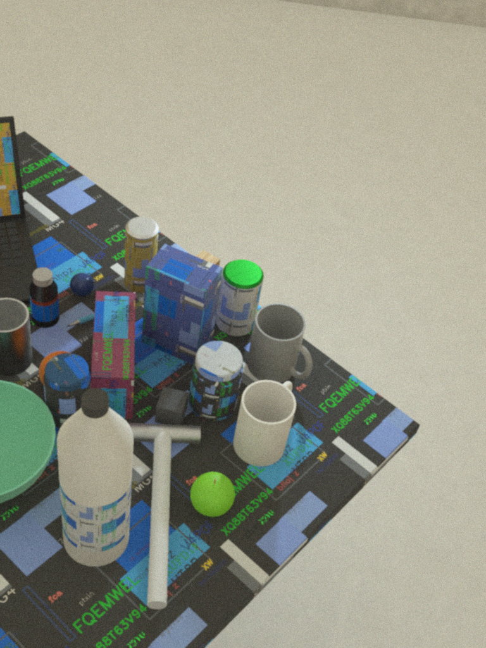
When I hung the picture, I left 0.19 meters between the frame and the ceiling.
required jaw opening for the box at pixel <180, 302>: 0.11 meters.
